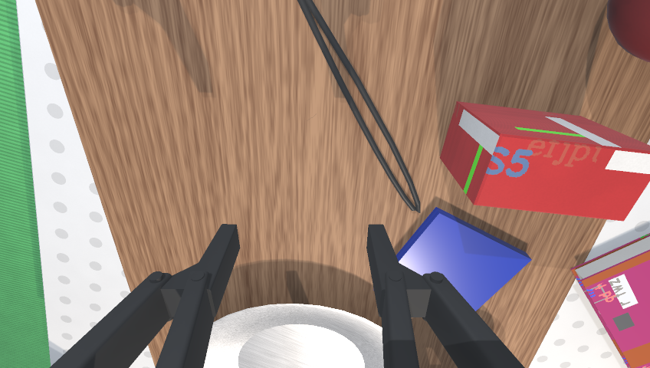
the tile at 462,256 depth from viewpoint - 217 millimetres
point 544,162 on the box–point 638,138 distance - 102 millimetres
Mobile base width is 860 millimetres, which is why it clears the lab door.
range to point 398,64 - 169 millimetres
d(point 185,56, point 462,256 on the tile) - 205 millimetres
